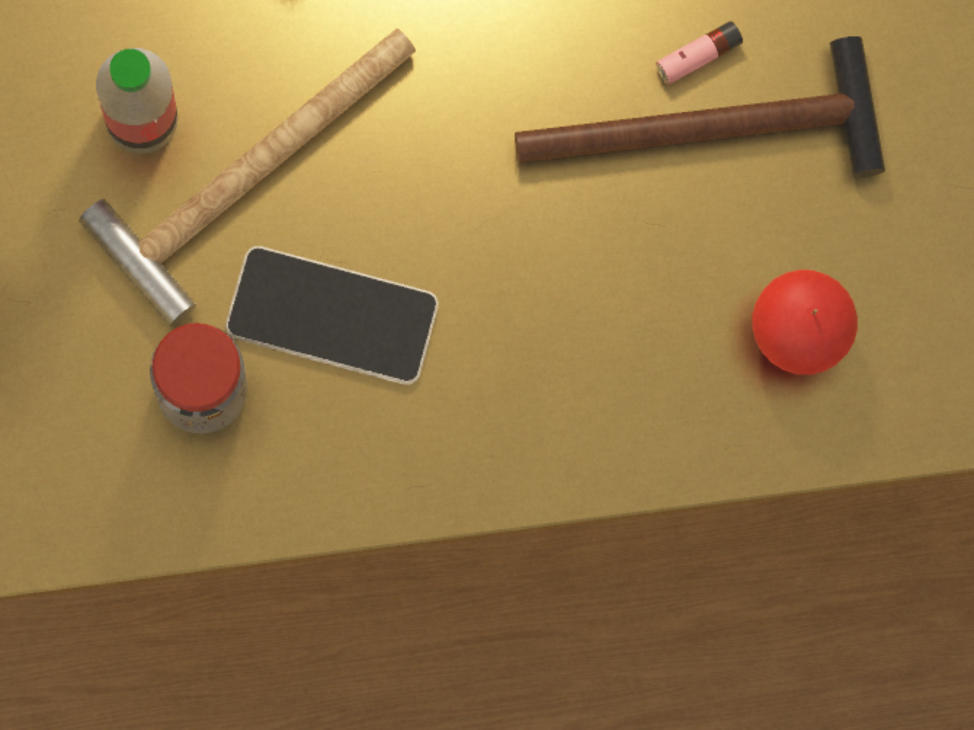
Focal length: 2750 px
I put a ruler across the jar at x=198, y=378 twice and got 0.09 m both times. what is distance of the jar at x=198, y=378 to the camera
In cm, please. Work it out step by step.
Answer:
True span ≈ 9.0 cm, as given
Opposite edges: (154, 389), (243, 367)
Apparent span = sqrt((243 - 154)^2 + (389 - 367)^2) = 92 px
Depth = focal length * true span / apparent span = 2750 * 9.0 / 92 = 269.0 cm
